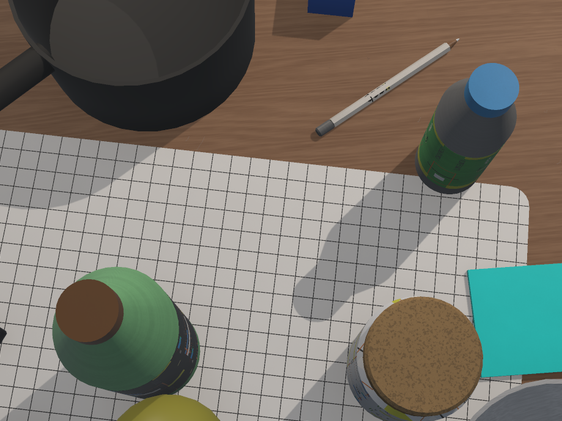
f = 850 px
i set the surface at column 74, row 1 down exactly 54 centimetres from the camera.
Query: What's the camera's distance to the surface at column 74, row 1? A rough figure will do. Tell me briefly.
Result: 54 centimetres.
